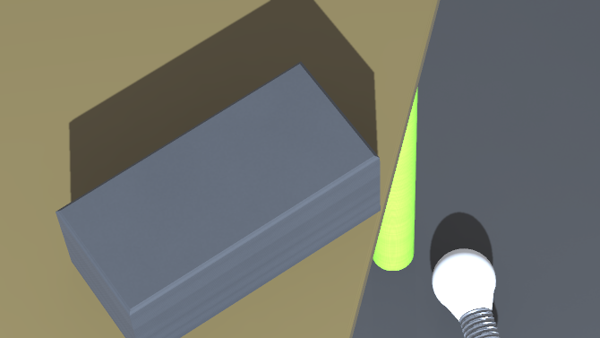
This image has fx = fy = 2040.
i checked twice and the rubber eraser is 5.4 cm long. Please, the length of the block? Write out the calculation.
Depth ≈ 52.7 cm
Edge pixels: (92, 291), (352, 125)
Size in the image = sqrt((352 - 92)^2 + (291 - 125)^2) = 308 px
Physical size = depth * size in the image / focal length = 52.7 * 308 / 2040 = 8.0 cm
